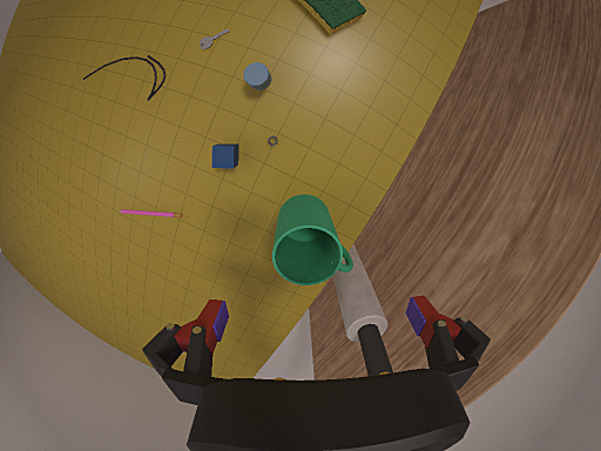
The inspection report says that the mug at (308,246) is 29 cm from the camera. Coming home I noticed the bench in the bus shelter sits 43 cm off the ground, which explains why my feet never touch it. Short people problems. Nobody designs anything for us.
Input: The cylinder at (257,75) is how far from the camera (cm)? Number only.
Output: 19.3
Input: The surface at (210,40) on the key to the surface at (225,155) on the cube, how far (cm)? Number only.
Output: 14.3
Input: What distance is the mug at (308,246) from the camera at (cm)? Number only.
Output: 29
